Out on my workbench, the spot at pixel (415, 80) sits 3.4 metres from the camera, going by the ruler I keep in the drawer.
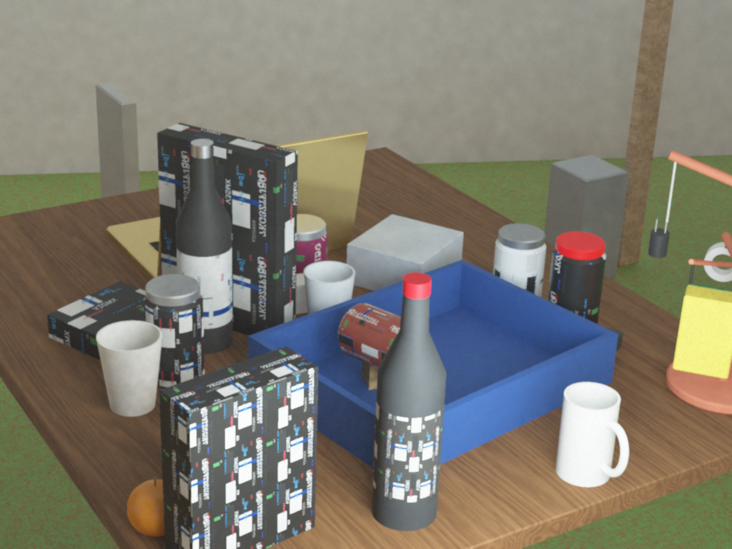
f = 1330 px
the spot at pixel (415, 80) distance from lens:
3.4 metres
